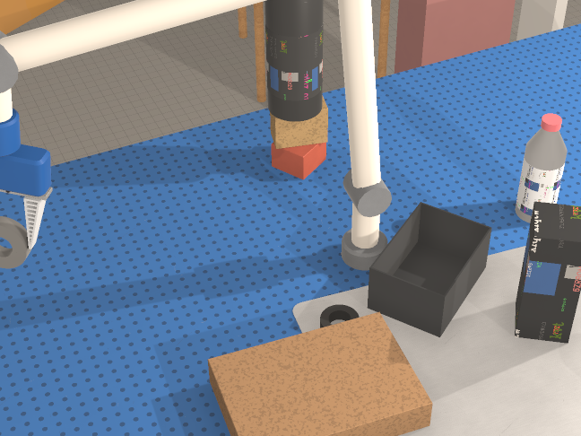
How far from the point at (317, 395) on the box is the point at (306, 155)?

~0.5 metres

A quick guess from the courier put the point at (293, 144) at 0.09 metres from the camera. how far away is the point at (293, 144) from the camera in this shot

~1.72 metres

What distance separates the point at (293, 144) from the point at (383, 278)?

~0.36 metres

